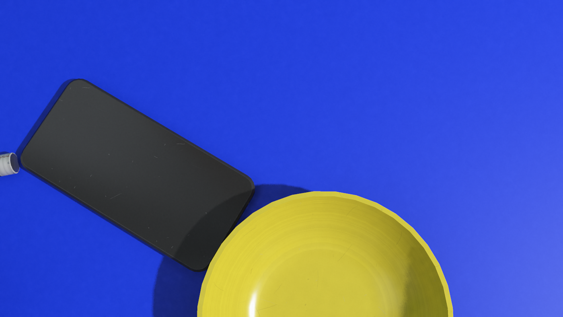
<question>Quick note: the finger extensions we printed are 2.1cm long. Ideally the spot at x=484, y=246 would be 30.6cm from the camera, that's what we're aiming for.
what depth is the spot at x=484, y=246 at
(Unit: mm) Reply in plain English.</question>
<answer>It's 377 mm away.</answer>
